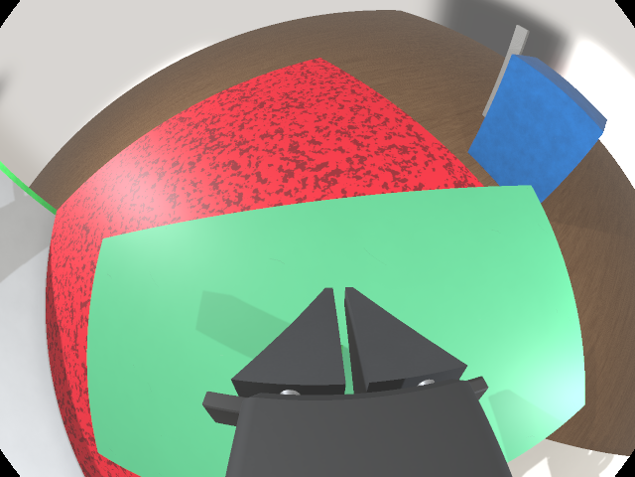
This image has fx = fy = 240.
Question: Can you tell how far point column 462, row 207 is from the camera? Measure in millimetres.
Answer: 245 millimeters.

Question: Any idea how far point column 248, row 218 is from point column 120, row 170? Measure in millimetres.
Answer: 339 millimeters.

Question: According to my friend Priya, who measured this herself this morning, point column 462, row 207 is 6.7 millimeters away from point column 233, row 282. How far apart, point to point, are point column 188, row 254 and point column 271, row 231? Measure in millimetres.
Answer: 104 millimeters.

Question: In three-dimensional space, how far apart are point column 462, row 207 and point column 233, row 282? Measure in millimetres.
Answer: 6.7 millimeters can't be right. It looks like about 273 millimeters.

